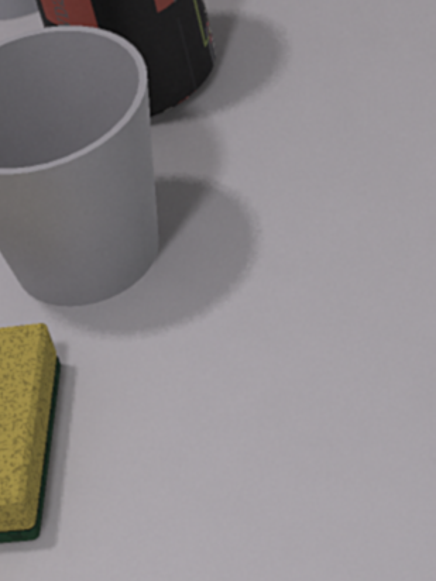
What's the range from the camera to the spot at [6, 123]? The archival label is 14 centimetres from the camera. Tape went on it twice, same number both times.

Its depth is about 79.4 centimetres.

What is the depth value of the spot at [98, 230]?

Its depth is about 75.3 centimetres.

